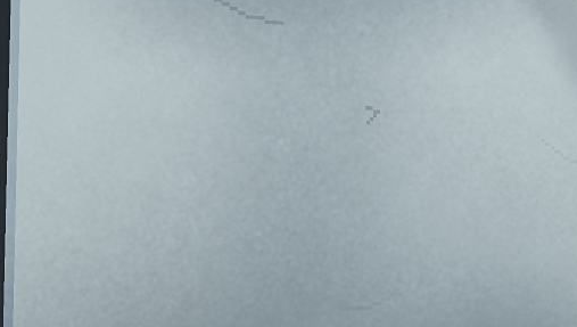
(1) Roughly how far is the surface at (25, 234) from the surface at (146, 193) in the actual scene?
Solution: 0.02 m
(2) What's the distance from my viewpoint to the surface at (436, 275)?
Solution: 0.113 m
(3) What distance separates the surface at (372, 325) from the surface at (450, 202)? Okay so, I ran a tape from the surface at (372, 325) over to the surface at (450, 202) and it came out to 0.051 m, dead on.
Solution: 0.051 m
